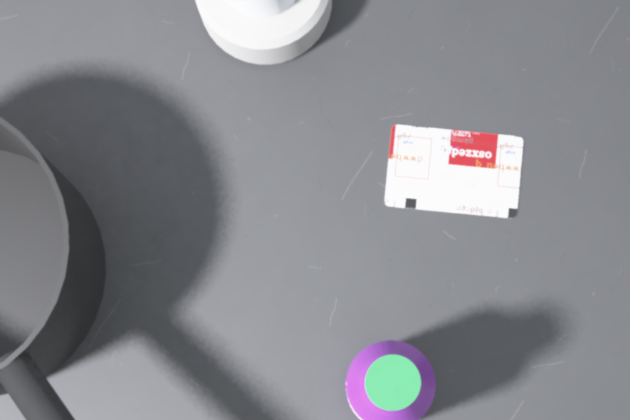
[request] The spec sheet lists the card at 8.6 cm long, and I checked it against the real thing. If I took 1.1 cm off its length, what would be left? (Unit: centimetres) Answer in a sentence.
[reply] That would be 7.5 cm.
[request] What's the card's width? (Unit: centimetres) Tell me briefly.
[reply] 5.3 cm wide.
